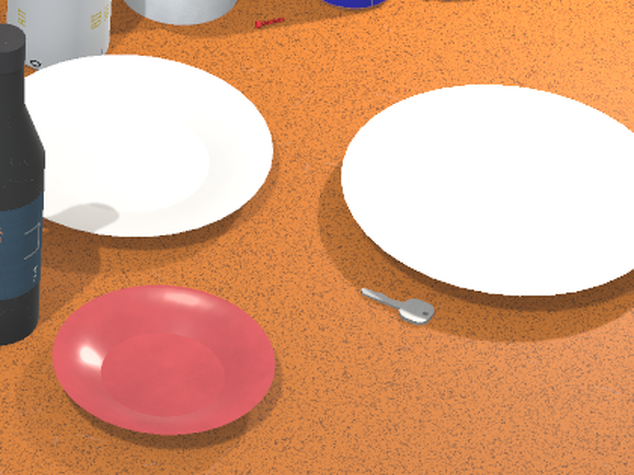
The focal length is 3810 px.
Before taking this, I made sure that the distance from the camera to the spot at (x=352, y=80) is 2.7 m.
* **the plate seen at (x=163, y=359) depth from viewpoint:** 2.5 m
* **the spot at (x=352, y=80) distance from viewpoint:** 2.7 m
